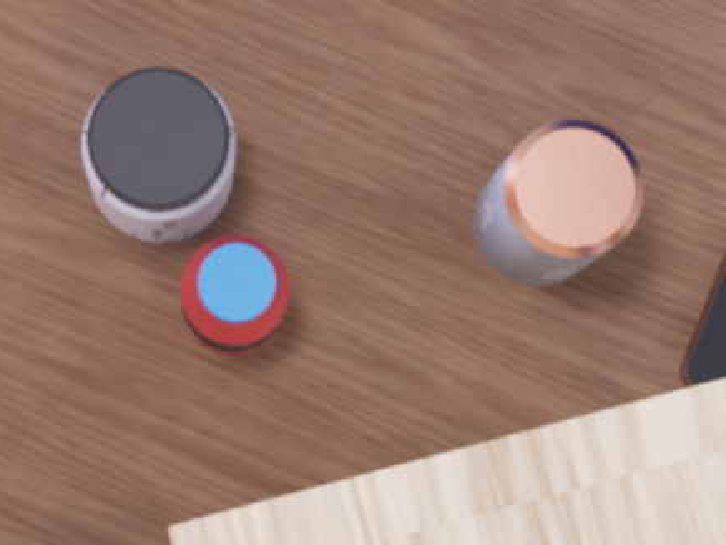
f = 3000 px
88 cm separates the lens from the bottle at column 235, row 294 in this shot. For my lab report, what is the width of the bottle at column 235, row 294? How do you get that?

Distance from the camera ≈ 88.0 cm (given)
Edges: (184, 278), (285, 311)
Span in pixels = √((285 - 184)² + (311 - 278)²) = 106 px
True span = distance from the camera · span in pixels / focal length = 88.0 · 106 / 3000 = 3.1 cm
